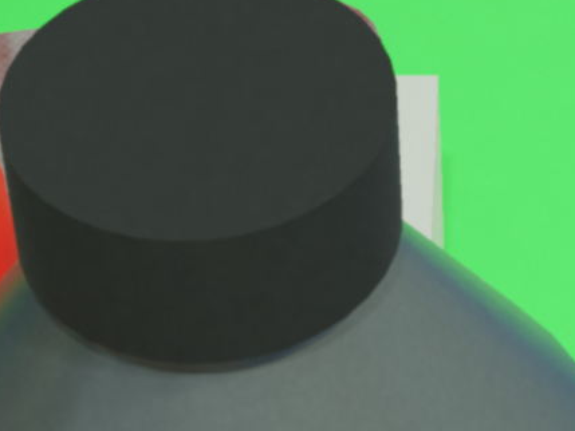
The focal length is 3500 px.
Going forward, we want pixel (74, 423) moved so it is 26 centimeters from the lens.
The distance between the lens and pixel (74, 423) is 26.9 centimeters.
